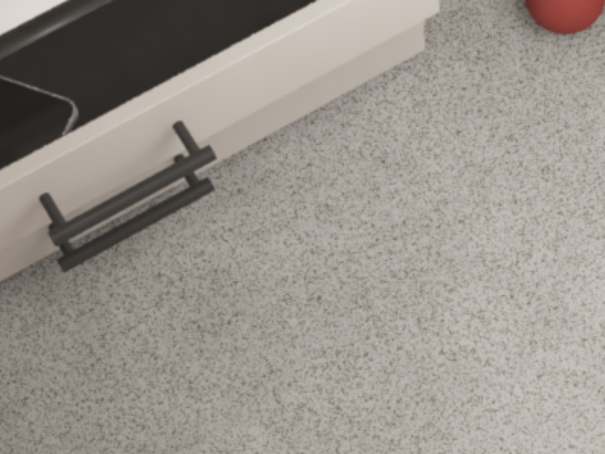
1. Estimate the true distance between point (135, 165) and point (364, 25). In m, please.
0.18 meters.
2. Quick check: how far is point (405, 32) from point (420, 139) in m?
0.08 meters.
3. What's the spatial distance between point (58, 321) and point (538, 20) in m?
0.41 meters.
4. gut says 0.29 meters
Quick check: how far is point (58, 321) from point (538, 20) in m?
0.41 meters.
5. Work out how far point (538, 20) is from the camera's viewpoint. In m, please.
1.55 meters.
